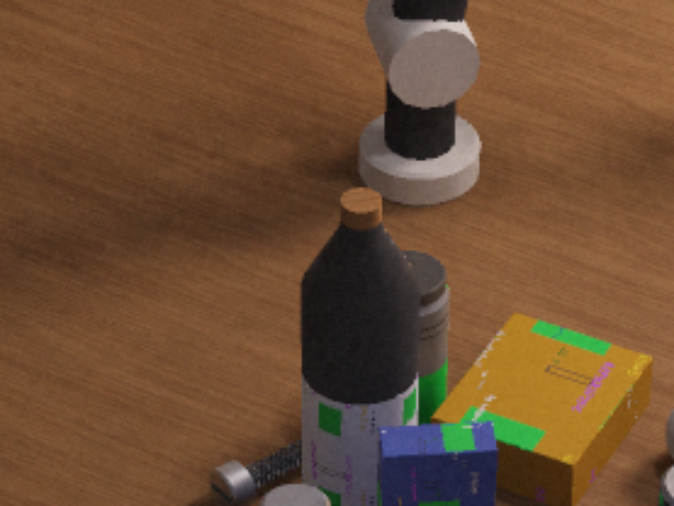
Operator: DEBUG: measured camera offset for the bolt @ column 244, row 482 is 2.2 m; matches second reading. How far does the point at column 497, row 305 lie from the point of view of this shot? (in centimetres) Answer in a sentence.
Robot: The camera sees the point at column 497, row 305 at a depth of 237cm.
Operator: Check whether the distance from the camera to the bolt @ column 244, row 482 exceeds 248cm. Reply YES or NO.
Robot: NO
